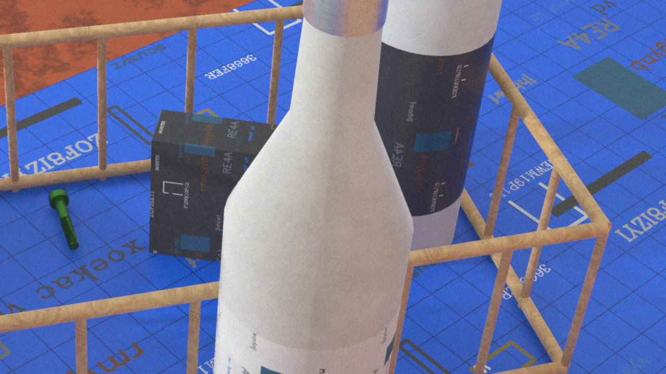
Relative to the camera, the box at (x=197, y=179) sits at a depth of 77.6 cm.
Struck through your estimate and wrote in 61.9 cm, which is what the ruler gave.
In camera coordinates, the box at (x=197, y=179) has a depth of 61.9 cm.
